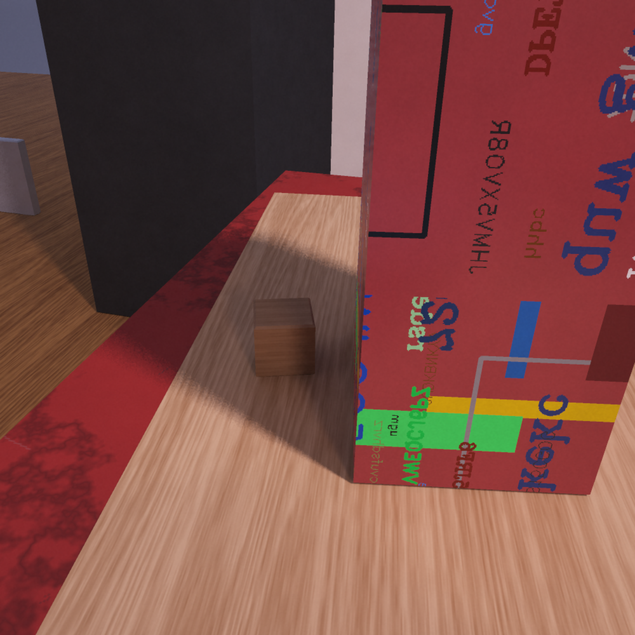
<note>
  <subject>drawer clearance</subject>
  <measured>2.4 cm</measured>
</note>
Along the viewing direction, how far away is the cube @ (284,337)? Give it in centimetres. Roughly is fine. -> Approximately 21 cm.
